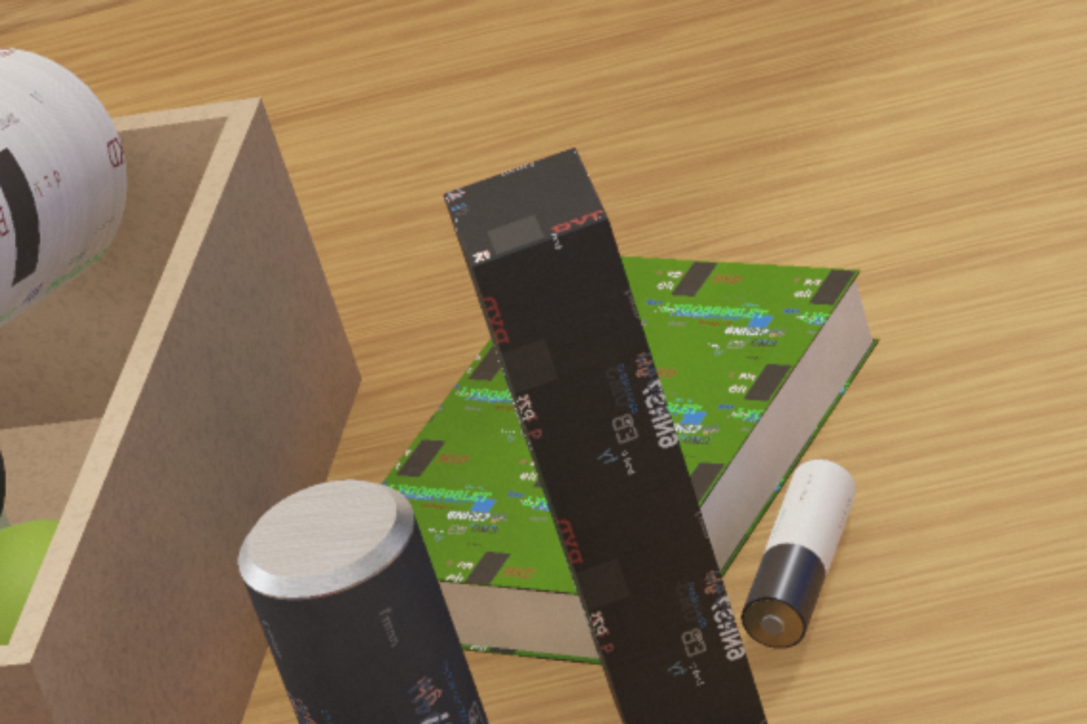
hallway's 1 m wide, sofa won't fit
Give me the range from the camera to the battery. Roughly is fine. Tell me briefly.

Relative to the camera, the battery sits at a depth of 1.5 m.

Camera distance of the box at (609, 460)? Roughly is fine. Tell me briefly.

The camera is separated from the box at (609, 460) by 1.4 m.

